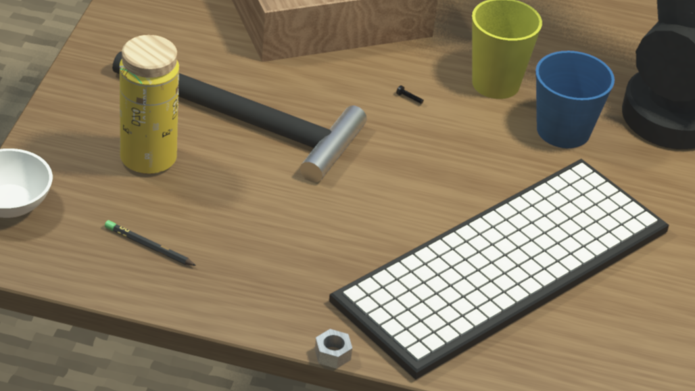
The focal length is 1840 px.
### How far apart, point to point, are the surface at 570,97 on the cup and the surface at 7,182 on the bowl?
about 2ft

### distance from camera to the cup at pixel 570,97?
about 7ft

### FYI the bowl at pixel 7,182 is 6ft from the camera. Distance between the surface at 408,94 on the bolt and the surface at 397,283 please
about 1ft

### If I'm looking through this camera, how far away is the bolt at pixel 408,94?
about 7ft

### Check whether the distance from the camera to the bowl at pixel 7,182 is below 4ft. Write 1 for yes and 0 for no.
0

